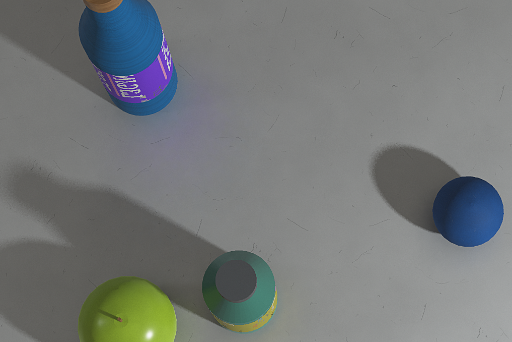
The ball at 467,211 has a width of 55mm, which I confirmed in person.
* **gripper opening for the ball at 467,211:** 55mm
